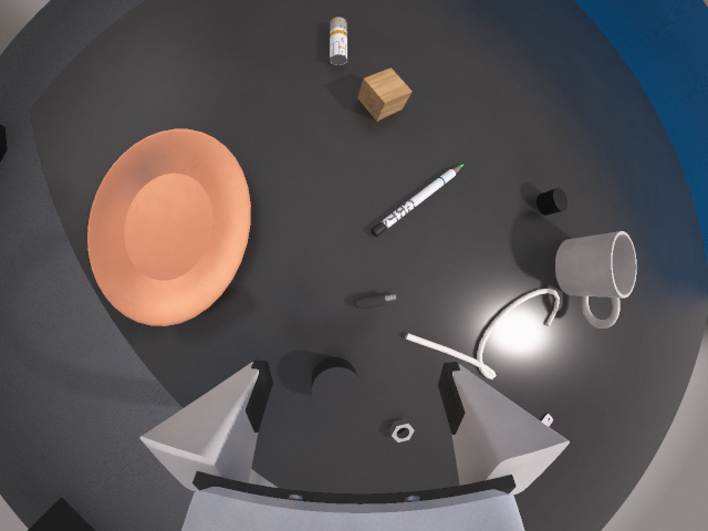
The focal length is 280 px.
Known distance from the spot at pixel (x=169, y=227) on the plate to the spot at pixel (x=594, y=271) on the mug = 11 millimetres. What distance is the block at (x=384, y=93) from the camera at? approx. 212 millimetres
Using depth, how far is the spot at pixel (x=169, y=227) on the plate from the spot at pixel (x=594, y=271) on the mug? I think there's been a mix-up: it looks like 402 millimetres, not 11 millimetres.
